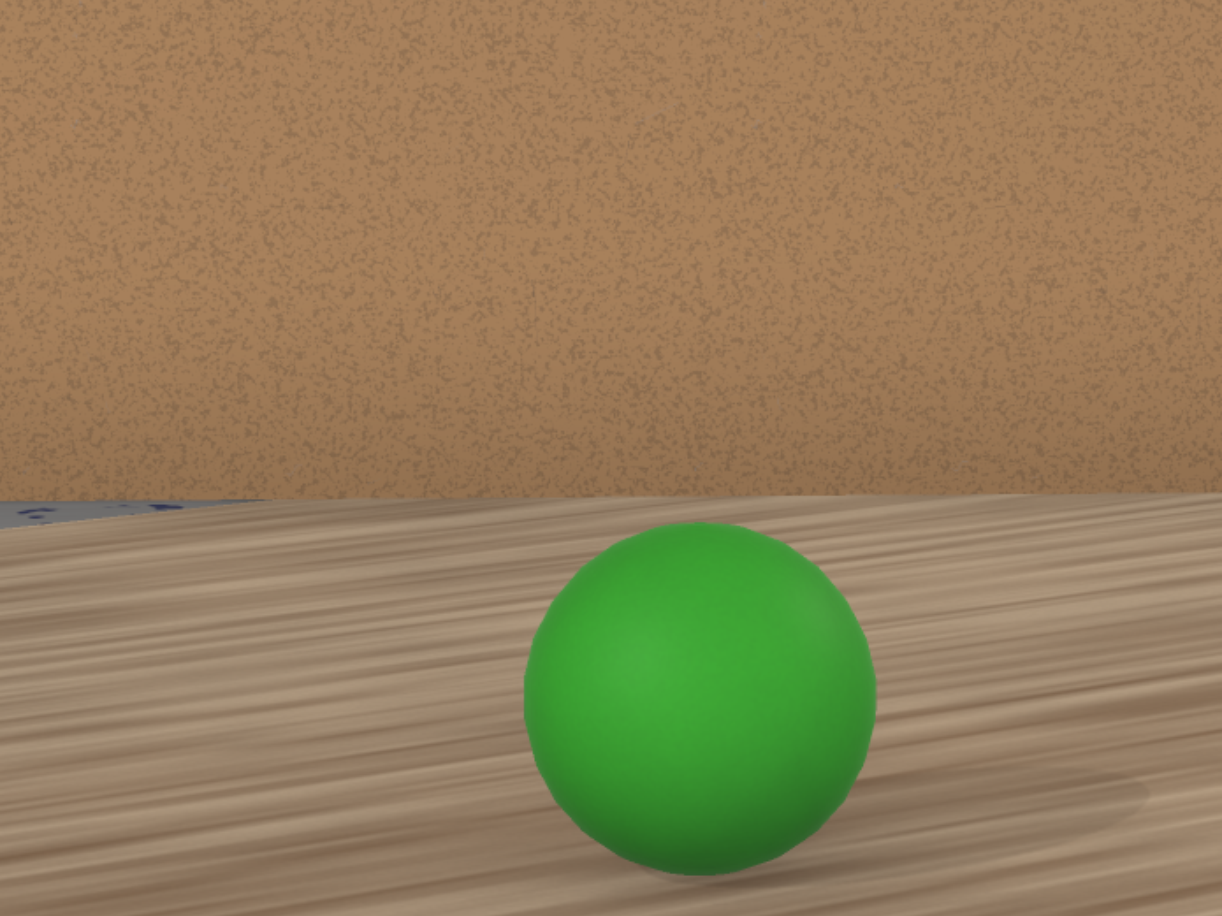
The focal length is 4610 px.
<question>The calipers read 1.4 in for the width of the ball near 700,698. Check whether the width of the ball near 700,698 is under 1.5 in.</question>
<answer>Yes.</answer>
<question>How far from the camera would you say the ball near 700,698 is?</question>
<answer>Approx. 18.1 in.</answer>
